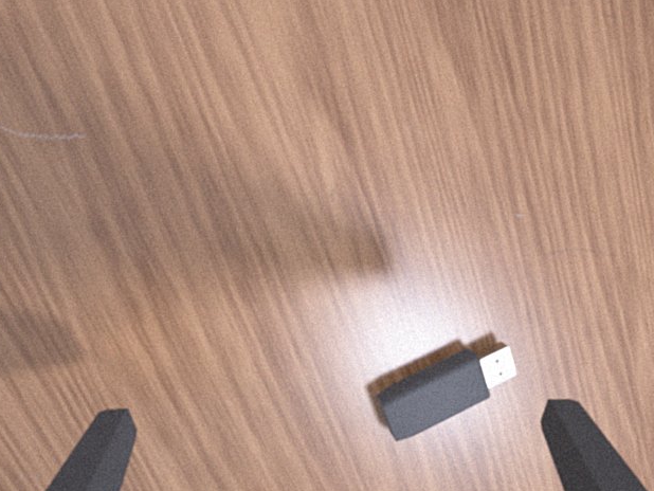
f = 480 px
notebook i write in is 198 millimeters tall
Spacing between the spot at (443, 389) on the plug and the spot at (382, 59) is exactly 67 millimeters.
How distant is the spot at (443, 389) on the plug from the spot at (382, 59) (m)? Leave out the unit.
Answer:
0.067
